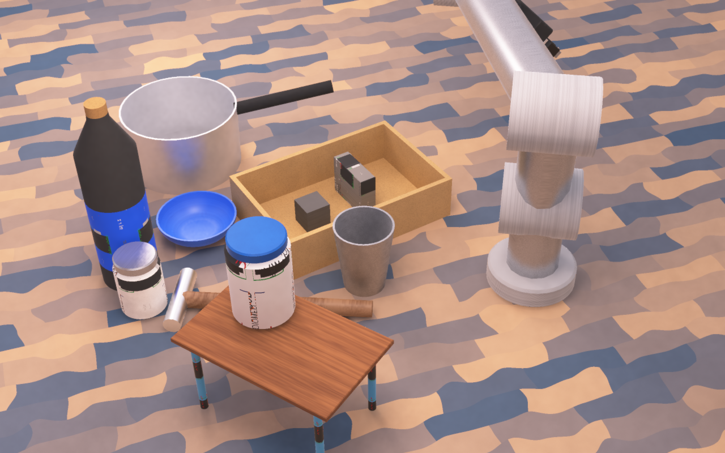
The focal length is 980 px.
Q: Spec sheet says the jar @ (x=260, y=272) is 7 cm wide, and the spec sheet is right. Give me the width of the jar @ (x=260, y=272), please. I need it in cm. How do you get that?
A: Actual span = 7.0 cm (from the question)
There's nothing to calculate: the width is 7.0 cm.
